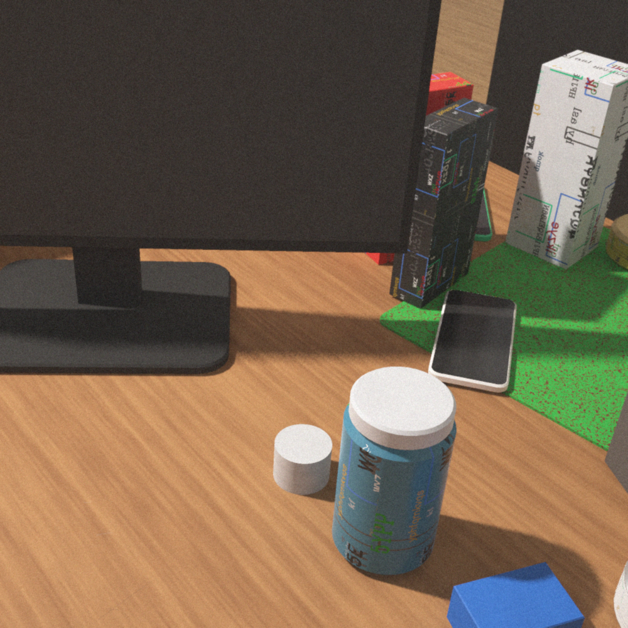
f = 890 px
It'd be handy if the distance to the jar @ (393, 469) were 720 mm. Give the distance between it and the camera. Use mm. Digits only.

525

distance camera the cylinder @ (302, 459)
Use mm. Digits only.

626

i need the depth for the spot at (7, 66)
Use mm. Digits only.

669

